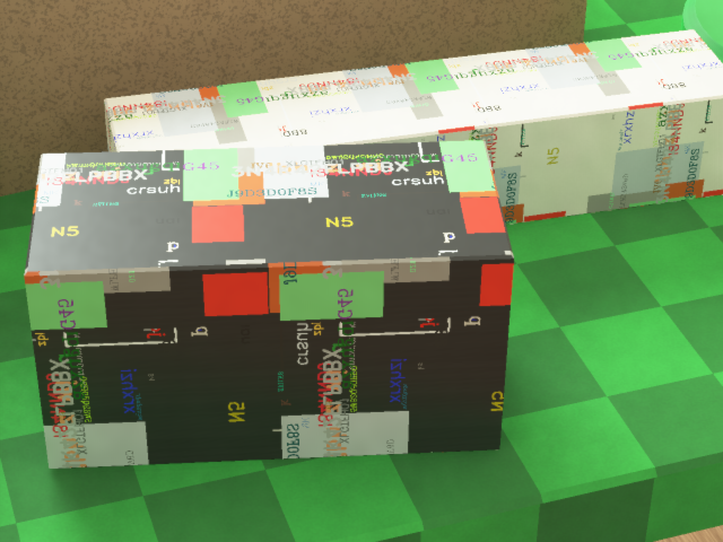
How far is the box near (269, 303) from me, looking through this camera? Around 46 centimetres
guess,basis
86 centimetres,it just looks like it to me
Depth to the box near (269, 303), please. Around 46 centimetres
